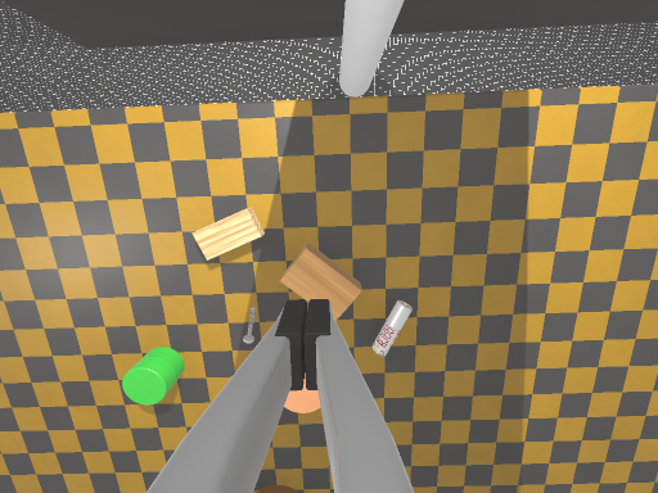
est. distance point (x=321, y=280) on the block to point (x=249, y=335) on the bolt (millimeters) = 89
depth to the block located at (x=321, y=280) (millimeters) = 217
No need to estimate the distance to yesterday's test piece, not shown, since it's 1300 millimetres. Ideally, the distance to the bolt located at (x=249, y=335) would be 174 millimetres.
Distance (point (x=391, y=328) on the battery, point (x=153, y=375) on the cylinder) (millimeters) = 203
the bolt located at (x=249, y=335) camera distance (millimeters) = 246
